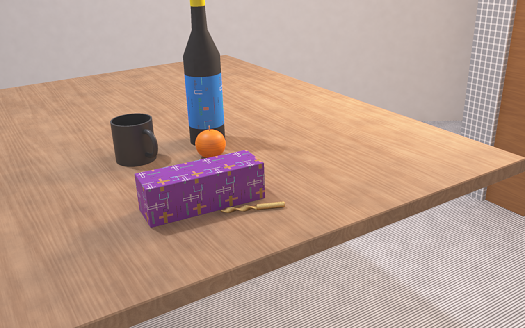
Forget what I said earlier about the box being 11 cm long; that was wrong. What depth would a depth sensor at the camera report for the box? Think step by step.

Real size ≈ 20.6 cm
Edges: (138, 201), (264, 174)
Size in the image = √((264 - 138)² + (201 - 174)²) = 129 px
Focal length ≈ 520 px
Distance from the camera = focal length × real size / size in the image = 520 × 20.6 / 129 = 83.0 cm
